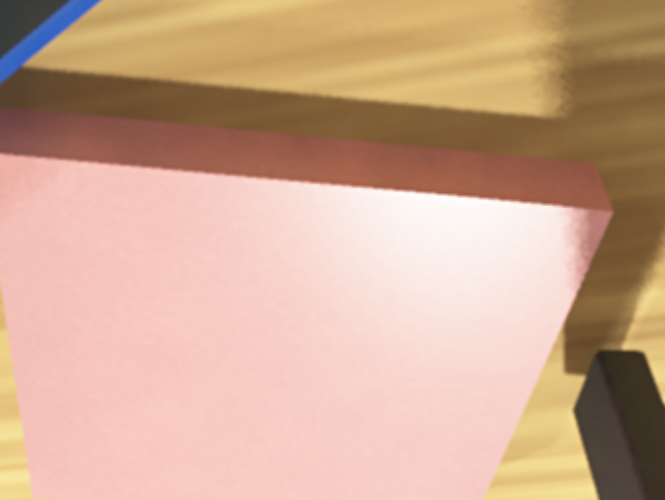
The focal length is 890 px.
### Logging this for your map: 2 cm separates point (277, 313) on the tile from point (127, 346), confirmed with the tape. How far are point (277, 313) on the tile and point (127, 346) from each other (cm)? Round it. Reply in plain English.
2 cm

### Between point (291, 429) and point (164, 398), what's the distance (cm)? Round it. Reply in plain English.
I get 2 cm.

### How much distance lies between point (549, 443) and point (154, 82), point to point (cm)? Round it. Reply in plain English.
I get 8 cm.

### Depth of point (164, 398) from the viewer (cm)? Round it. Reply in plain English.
The depth is 12 cm.

